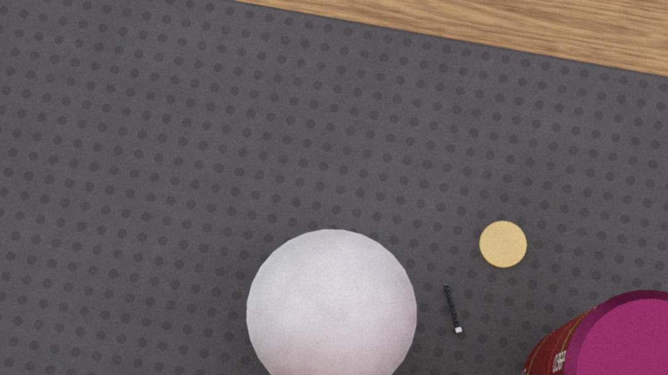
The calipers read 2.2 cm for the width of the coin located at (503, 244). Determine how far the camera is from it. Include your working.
Physical size: about 2.2 cm (your figure)
Edges: (479, 244), (526, 244)
Size in pixels = 526 - 479 = 47 px
Focal length: about 1350 px
Depth = focal length * physical size / size in pixels = 1350 * 2.2 / 47 = 63.2 cm
